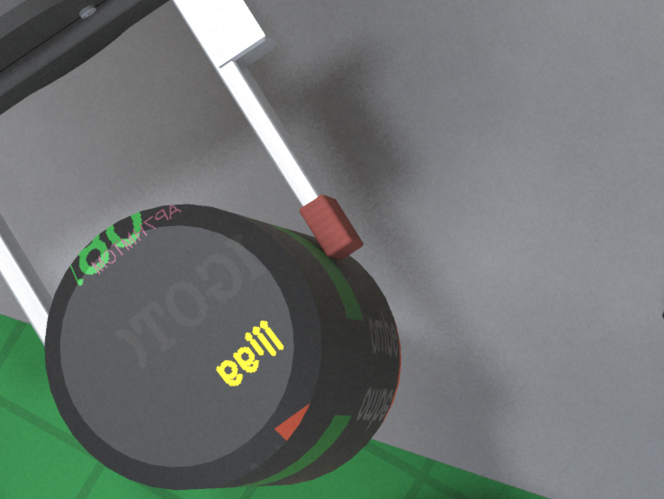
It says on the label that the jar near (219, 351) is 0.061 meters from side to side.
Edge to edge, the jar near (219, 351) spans 0.061 meters.
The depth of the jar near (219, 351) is 0.739 meters.
